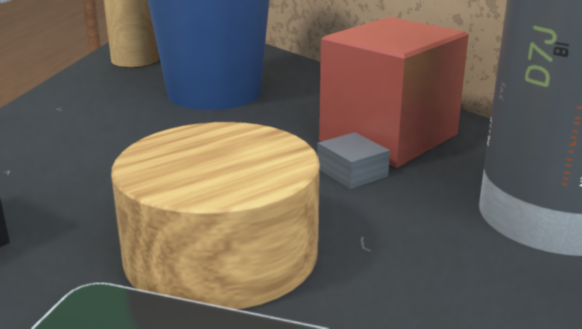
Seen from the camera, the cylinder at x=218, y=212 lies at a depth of 17.4 cm.
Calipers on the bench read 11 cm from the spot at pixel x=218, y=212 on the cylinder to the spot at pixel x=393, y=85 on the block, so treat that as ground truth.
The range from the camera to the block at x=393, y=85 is 26 cm.
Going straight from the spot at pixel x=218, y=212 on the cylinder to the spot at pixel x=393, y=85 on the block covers 11 cm.
